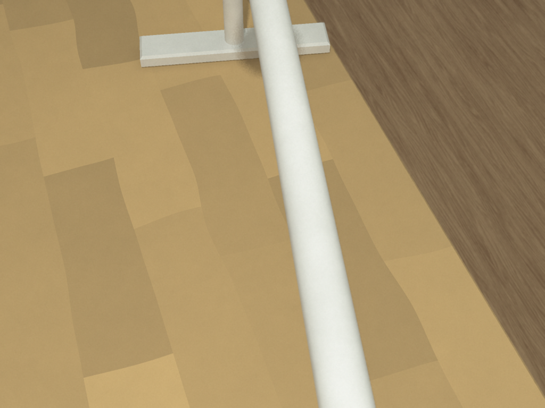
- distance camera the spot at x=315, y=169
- 26.8 cm
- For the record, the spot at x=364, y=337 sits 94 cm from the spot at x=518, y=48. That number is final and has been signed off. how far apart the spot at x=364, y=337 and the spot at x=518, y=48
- 94 cm
